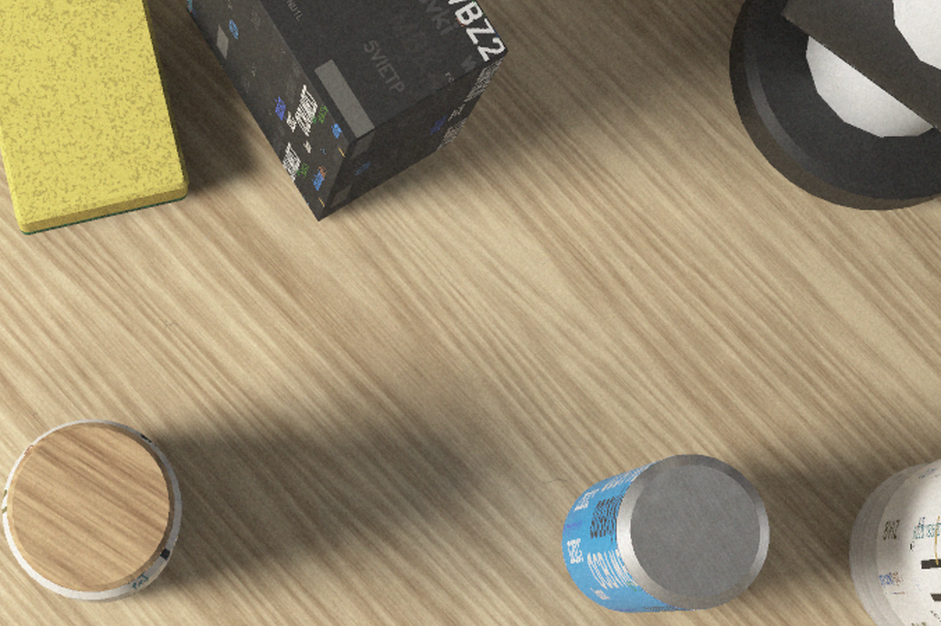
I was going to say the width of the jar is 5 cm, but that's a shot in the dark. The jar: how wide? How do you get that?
Depth ≈ 91.5 cm
Edges: (7, 481), (176, 537)
Size in the image = √((176 - 7)² + (537 - 481)²) = 178 px
Focal length ≈ 2680 px
True size = depth · size in the image / focal length = 91.5 · 178 / 2680 = 6.1 cm
